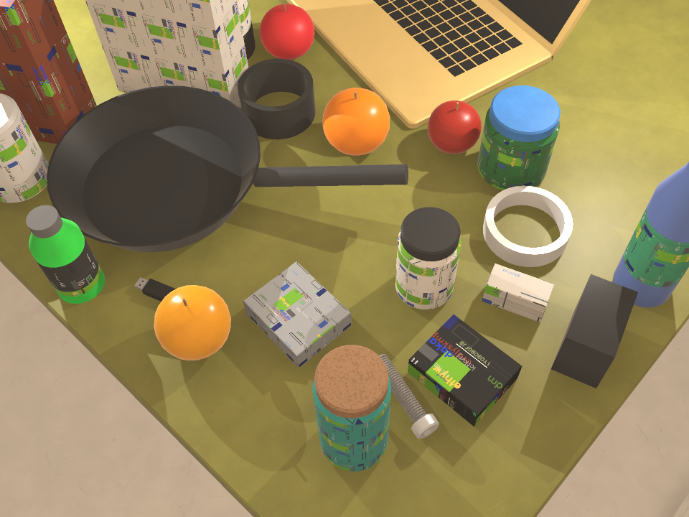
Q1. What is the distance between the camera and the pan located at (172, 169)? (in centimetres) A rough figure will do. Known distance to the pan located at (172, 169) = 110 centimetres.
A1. 110

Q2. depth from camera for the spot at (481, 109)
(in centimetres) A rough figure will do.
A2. 116

